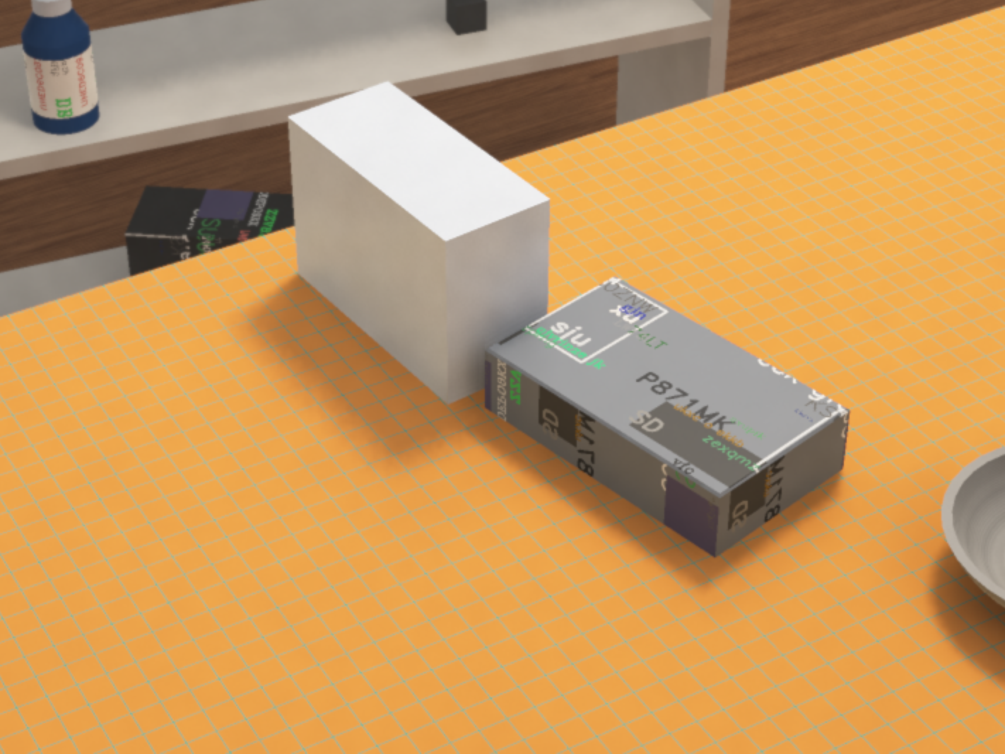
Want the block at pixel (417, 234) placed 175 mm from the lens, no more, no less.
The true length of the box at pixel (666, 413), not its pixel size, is 98 mm.
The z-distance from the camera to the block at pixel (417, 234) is 659 mm.
